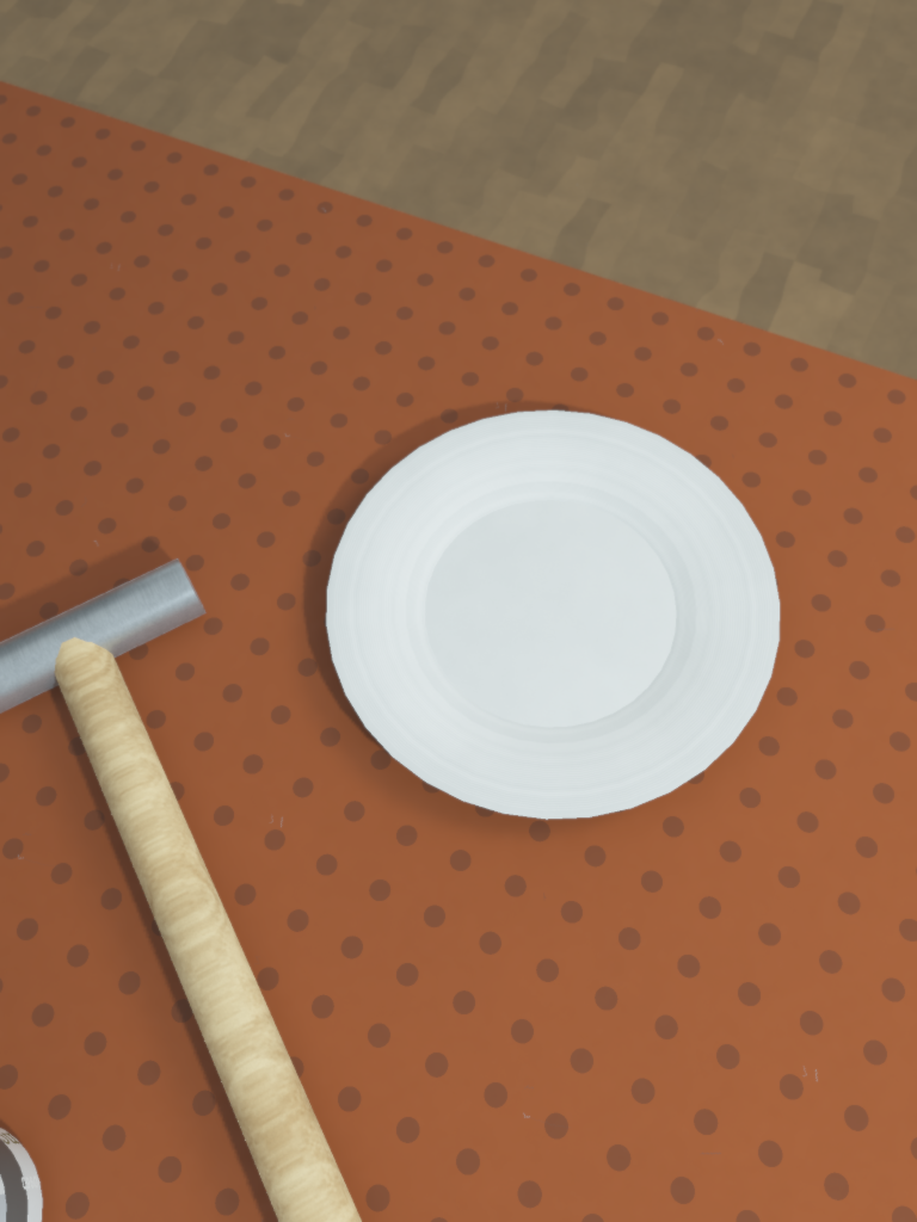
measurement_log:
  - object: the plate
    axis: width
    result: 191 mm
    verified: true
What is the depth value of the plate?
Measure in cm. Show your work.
Actual span ≈ 19.1 cm (as stated)
Edge pixels: (327, 614), (779, 614)
Span in the image = 779 - 327 = 452 px
Focal length ≈ 1080 px
Depth = focal length × actual span / span in the image = 1080 × 19.1 / 452 = 45.6 cm
